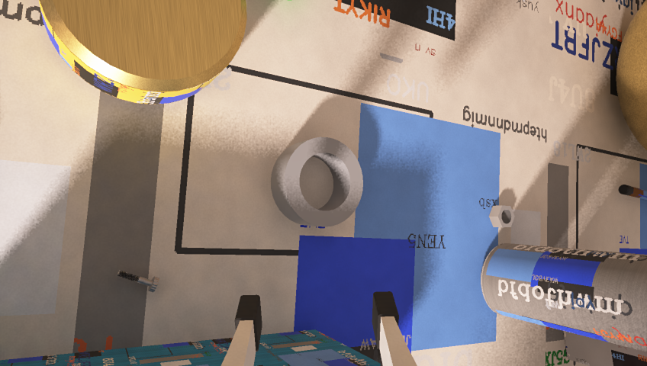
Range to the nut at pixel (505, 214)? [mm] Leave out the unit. 330
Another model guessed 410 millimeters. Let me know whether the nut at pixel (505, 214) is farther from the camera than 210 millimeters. yes
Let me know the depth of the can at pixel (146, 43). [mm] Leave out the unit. 182
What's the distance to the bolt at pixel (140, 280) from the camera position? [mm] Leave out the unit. 204
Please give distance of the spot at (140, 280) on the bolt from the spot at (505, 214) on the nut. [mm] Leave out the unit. 257
